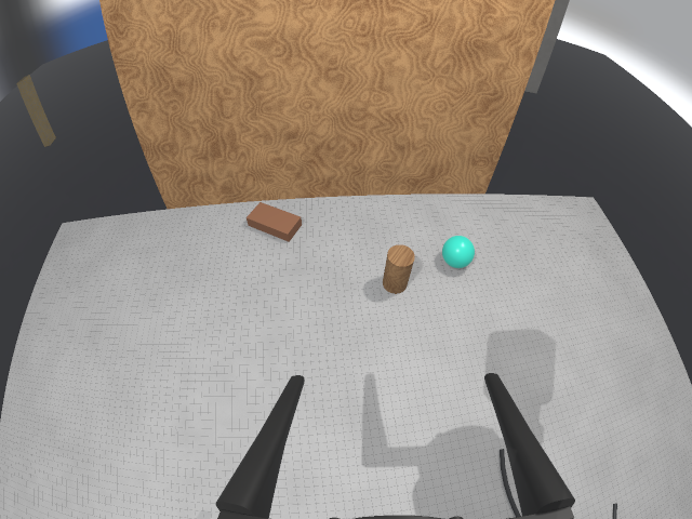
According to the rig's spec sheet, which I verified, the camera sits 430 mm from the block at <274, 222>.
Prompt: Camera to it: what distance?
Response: 430 mm

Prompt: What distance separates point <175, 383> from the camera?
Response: 318 mm

